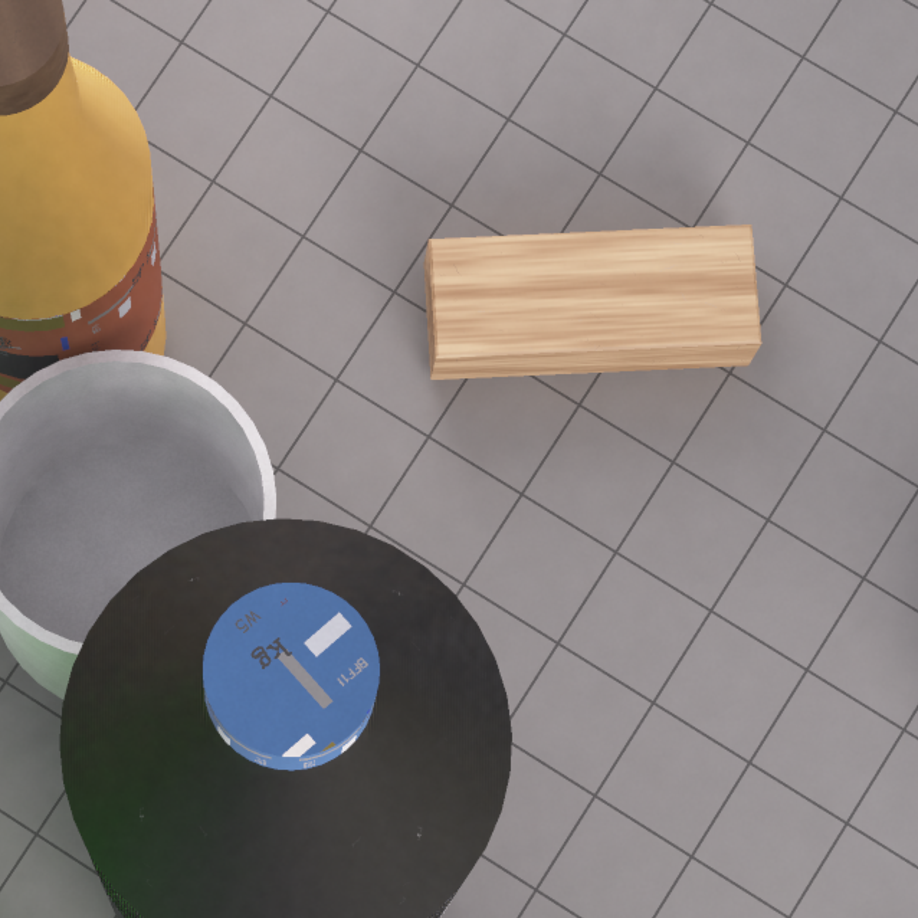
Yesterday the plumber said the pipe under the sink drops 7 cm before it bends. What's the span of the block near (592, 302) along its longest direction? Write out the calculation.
Distance ≈ 82.3 cm
Opposite edges: (426, 309), (758, 294)
Apparent size = √((758 - 426)² + (309 - 294)²) = 332 px
Focal length ≈ 3030 px
True size = distance × apparent size / focal length = 82.3 × 332 / 3030 = 9.0 cm
